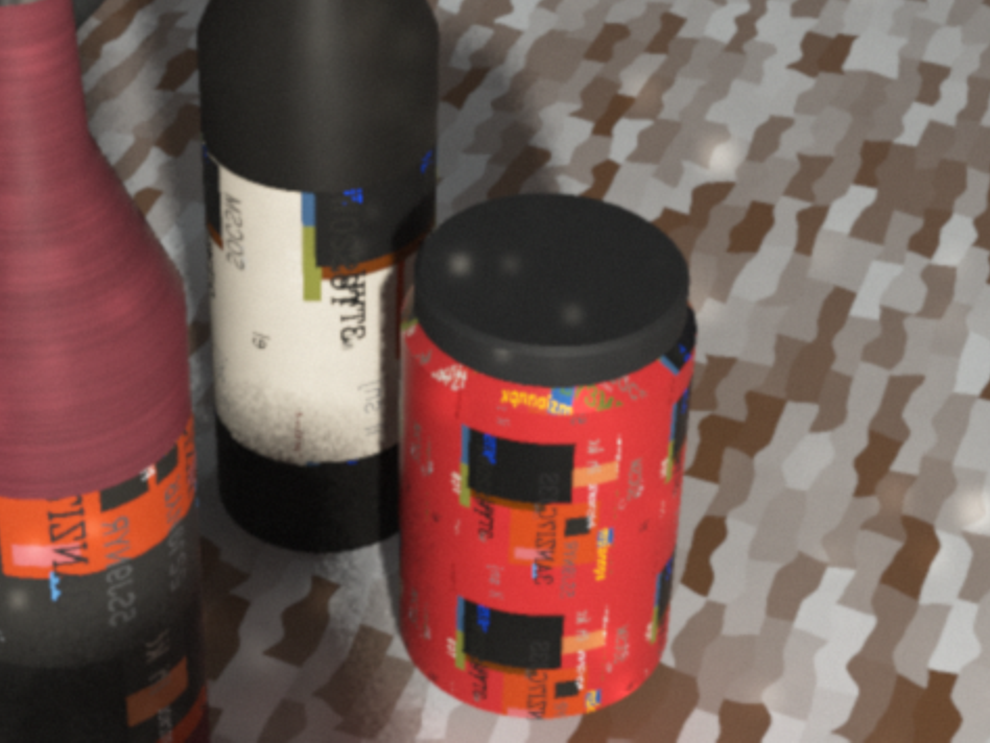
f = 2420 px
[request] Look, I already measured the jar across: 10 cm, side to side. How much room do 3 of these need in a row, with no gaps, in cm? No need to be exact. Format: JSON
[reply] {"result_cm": 30}
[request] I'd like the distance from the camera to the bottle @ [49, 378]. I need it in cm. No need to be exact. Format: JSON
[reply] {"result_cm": 70}
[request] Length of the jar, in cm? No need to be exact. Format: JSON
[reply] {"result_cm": 19}
